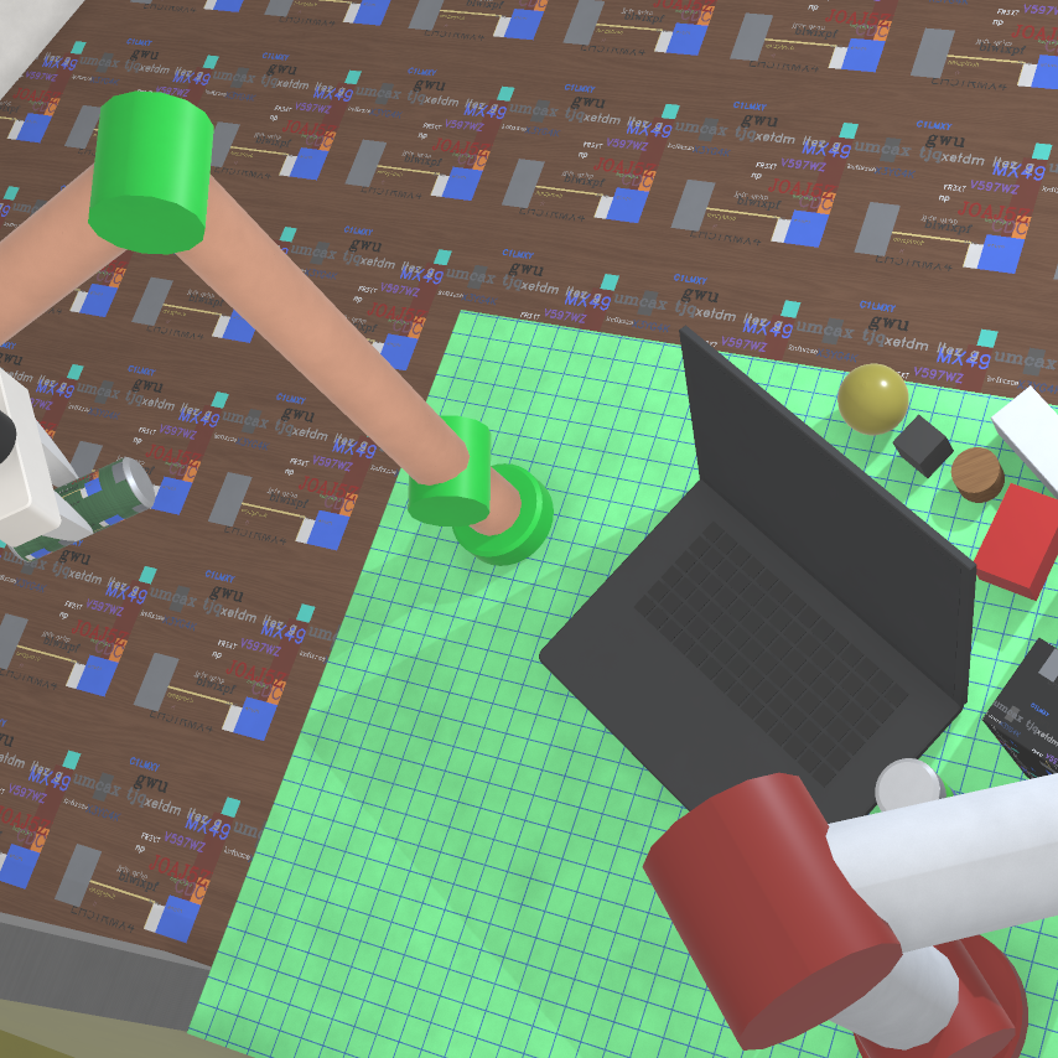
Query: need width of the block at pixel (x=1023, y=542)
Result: 0.2 feet.
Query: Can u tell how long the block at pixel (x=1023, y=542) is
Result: 0.3 feet.
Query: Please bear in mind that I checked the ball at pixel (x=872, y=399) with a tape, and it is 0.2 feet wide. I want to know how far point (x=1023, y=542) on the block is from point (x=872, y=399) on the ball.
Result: 0.6 feet.
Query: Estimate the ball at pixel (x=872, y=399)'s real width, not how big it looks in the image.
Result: 0.2 feet.
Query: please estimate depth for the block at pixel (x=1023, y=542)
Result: 5 feet.
